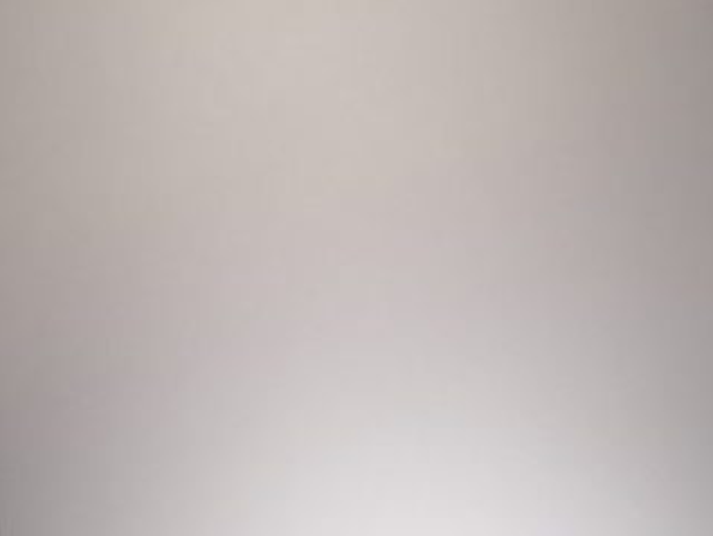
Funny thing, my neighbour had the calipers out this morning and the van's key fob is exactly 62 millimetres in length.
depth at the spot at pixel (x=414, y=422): 103 millimetres
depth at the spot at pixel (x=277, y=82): 92 millimetres
